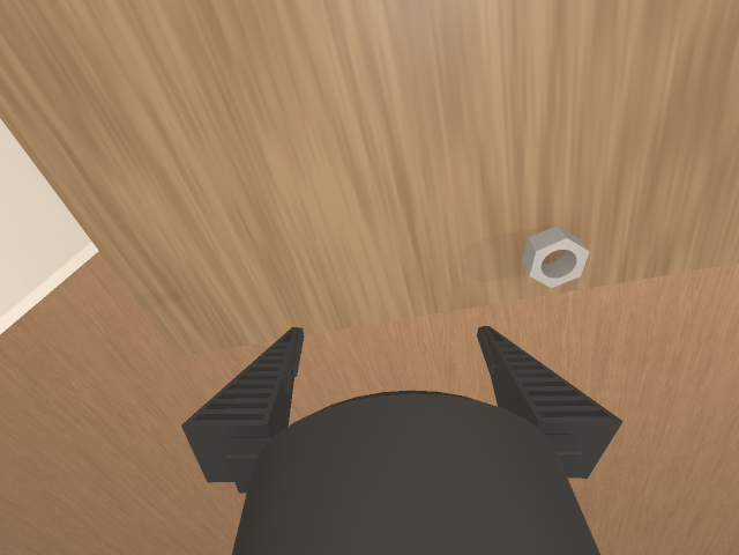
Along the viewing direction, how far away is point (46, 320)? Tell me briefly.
1.391 metres.
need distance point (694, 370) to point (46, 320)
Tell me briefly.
~2.362 metres
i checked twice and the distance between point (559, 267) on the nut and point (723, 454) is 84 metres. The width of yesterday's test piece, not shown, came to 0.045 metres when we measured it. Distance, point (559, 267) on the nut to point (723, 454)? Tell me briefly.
About 2.253 metres, going by the photo. Is 84 metres a typo?
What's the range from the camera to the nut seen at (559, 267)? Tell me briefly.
0.203 metres, roughly.
